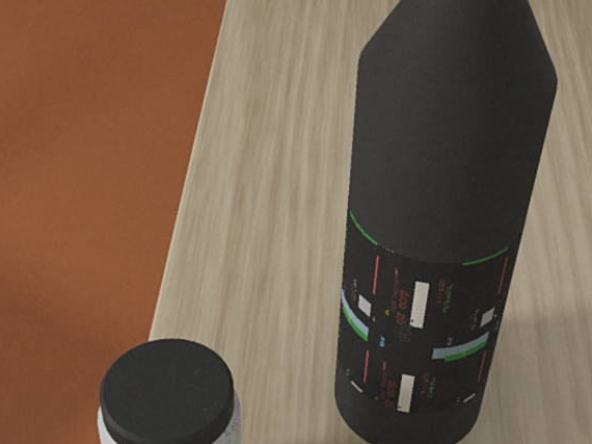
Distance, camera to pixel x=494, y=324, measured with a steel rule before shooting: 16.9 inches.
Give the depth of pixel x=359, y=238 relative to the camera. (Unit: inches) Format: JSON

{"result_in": 15.8}

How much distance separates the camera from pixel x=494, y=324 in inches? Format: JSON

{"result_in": 16.9}

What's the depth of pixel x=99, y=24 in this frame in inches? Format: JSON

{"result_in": 78.9}

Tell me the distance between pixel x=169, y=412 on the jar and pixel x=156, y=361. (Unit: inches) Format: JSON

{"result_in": 1}

